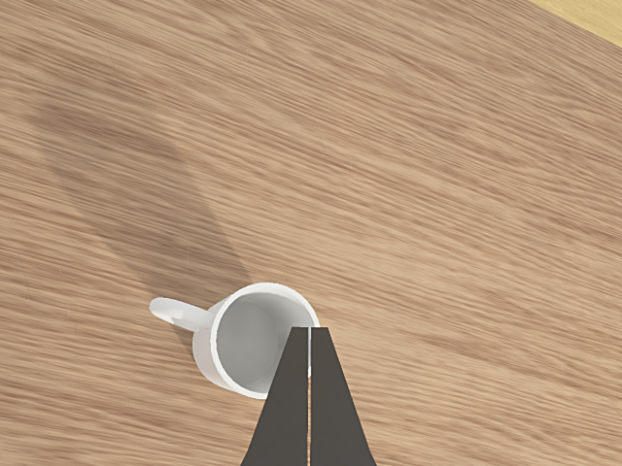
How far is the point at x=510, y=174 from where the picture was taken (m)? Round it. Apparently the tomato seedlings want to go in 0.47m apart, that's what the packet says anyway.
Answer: 0.5
